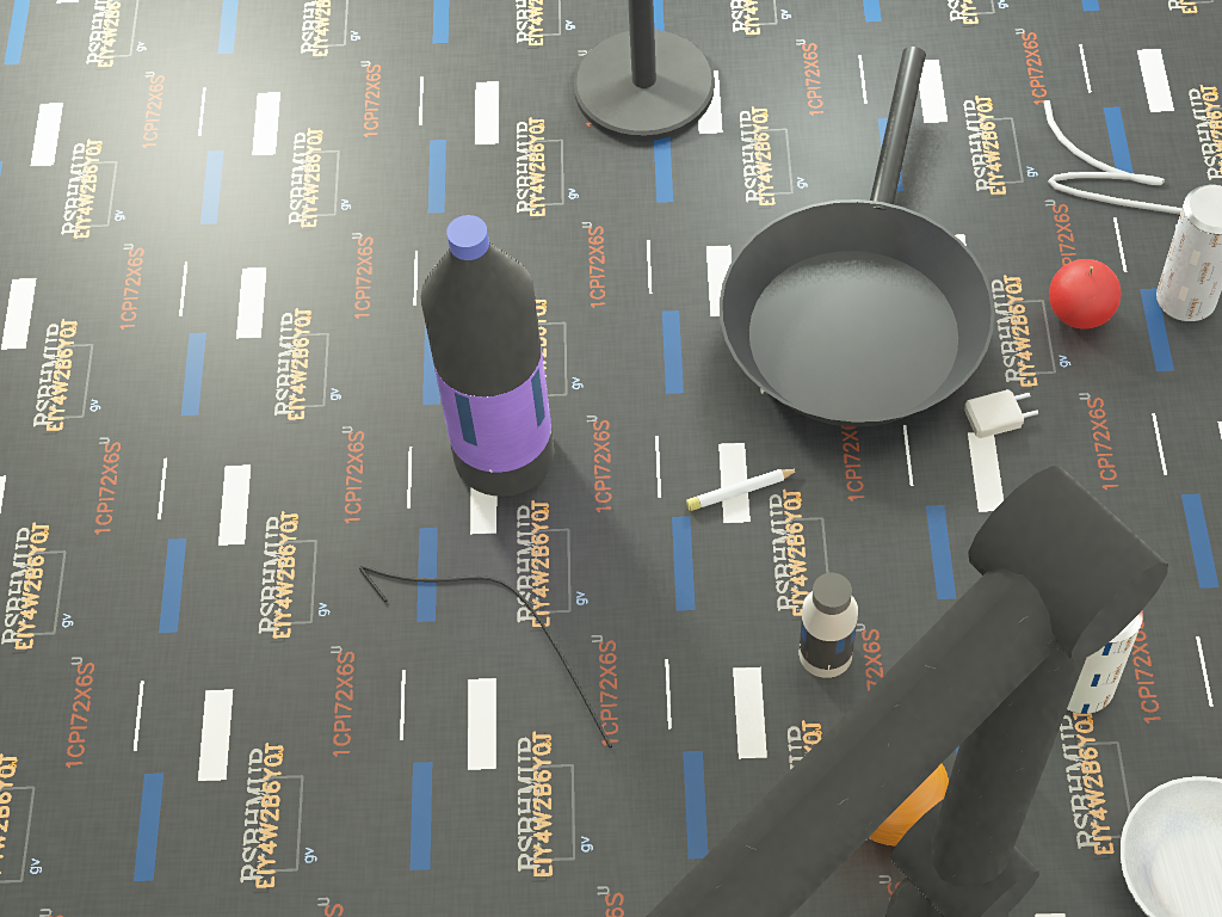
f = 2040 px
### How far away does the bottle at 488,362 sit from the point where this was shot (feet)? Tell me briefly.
Roughly 5.2ft.

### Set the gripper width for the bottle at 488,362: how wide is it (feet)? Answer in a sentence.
My estimate is 0.3ft.

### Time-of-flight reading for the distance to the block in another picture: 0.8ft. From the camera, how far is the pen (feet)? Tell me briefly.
Roughly 5.7ft from the viewpoint.

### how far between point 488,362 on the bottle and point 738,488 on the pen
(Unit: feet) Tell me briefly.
Somewhere around 0.9ft.

